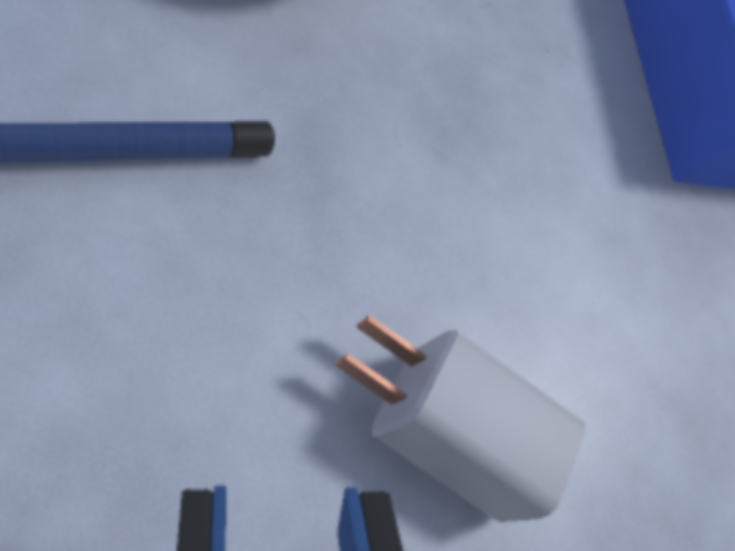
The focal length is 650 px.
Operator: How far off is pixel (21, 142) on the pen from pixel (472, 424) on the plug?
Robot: 12.8 cm
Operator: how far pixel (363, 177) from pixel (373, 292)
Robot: 3.7 cm
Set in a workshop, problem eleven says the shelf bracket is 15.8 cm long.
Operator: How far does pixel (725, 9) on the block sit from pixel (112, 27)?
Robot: 20.1 cm
